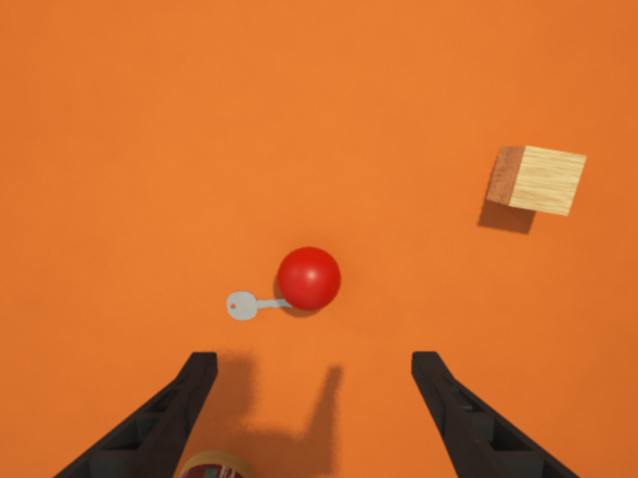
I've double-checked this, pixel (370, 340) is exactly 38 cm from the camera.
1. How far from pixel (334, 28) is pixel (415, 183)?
approximately 14.1 cm
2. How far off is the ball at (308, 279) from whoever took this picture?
approximately 31.3 cm
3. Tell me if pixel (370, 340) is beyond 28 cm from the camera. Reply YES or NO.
YES
